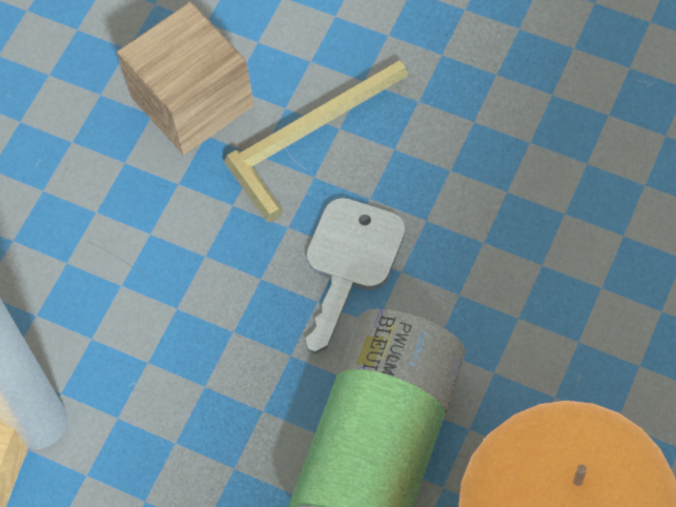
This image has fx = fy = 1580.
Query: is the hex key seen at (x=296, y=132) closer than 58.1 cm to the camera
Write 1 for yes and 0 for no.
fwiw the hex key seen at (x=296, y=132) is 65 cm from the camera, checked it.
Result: 0
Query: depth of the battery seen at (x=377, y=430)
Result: 55.5 cm
